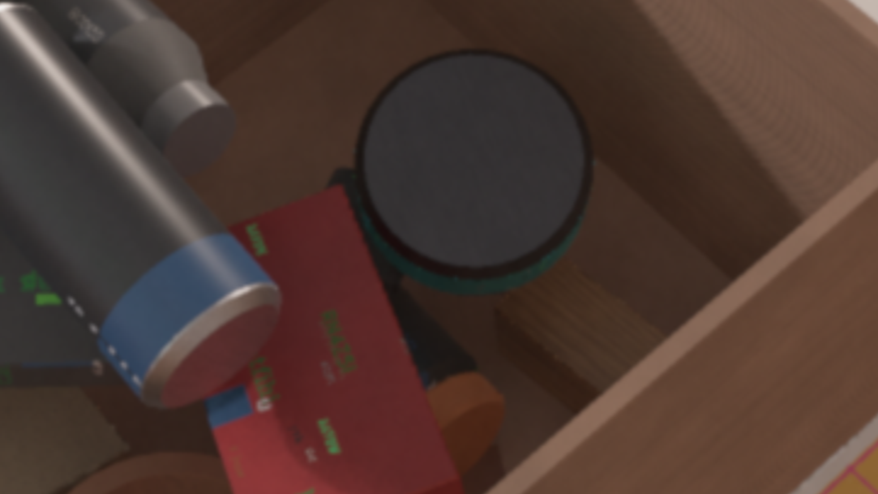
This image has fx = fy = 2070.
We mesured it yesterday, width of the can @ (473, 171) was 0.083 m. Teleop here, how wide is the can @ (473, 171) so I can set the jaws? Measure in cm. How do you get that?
Real span = 8.3 cm (as stated)
So the width is 8.3 cm.
